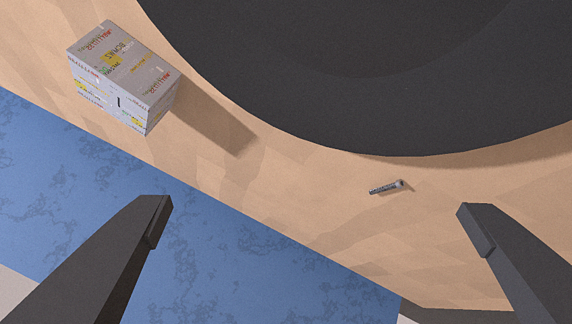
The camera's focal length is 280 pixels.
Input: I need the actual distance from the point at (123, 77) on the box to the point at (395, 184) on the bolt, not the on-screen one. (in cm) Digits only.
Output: 22.7
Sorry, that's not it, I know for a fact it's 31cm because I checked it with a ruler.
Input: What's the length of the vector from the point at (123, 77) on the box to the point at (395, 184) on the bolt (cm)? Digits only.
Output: 31
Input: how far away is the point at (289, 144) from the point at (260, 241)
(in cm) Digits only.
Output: 47.7
